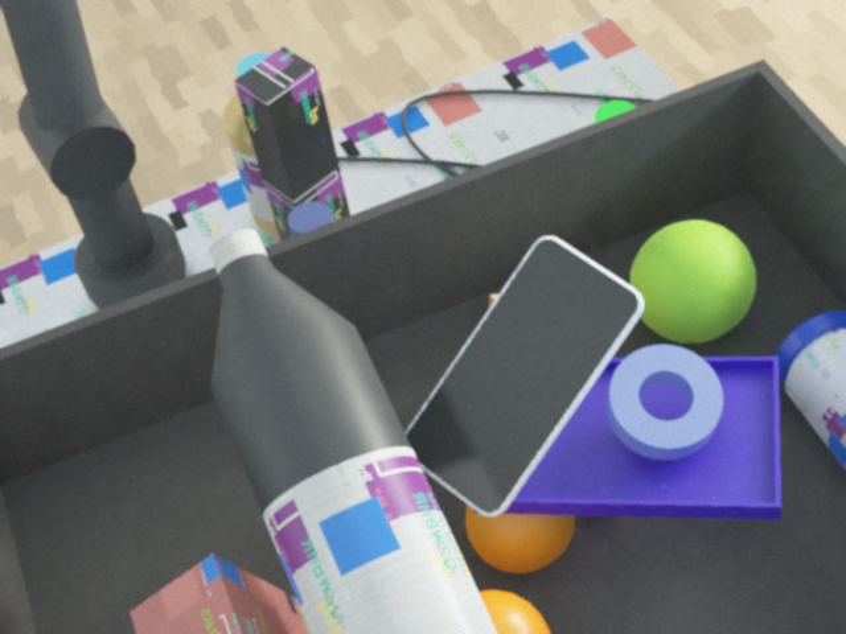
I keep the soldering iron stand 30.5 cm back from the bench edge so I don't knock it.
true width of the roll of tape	6.5 cm.
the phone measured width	7.5 cm.
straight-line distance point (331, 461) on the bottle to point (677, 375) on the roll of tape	22.5 cm.
